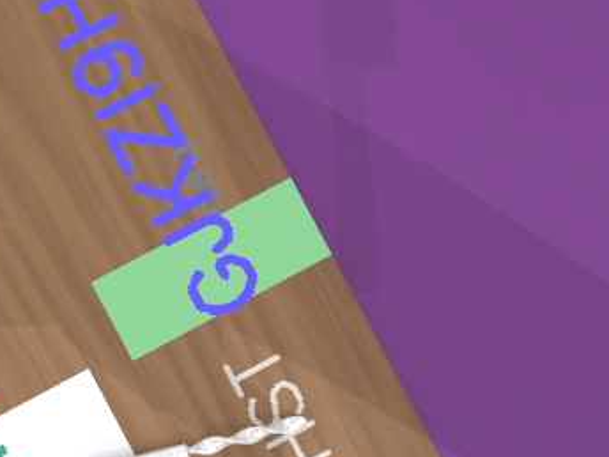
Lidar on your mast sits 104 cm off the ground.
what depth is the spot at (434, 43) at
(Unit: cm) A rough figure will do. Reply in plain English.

24 cm or so.

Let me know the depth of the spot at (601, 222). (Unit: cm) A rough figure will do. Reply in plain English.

About 25 cm from the camera.

